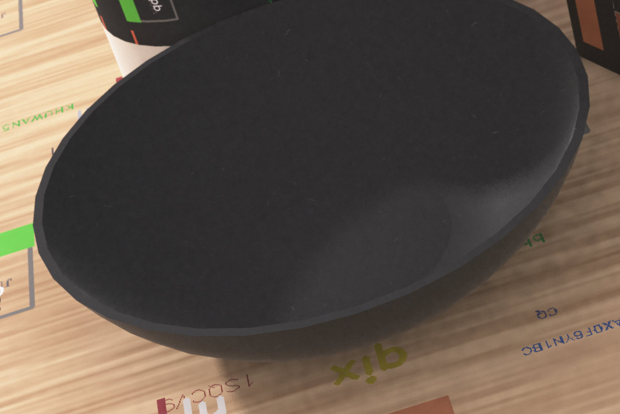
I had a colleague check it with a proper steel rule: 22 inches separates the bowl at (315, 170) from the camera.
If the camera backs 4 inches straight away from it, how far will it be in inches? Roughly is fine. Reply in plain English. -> That would be 26 inches.
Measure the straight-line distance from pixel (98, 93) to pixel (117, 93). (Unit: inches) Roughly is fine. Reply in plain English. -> The Euclidean distance from pixel (98, 93) to pixel (117, 93) measures 4 inches.
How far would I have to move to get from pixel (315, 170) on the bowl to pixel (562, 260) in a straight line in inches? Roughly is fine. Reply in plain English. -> Taking depth into account, pixel (315, 170) on the bowl and pixel (562, 260) are 4 inches apart.
